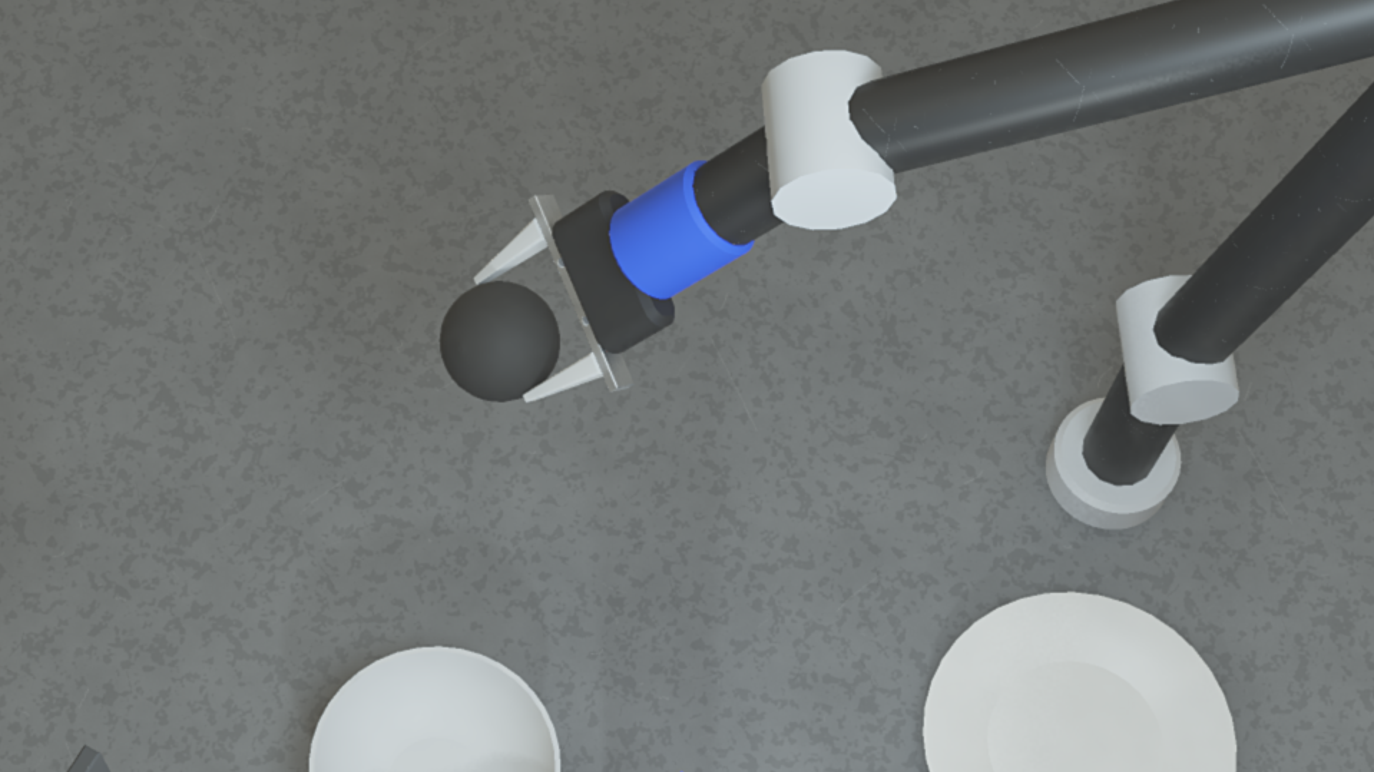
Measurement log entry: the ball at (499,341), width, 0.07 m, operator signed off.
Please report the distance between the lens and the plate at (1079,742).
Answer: That's 1.65 m.
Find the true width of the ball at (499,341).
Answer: 0.07 m
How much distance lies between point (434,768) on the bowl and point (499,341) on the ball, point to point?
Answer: Straight line: 0.33 m.
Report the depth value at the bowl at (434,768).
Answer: 1.64 m.
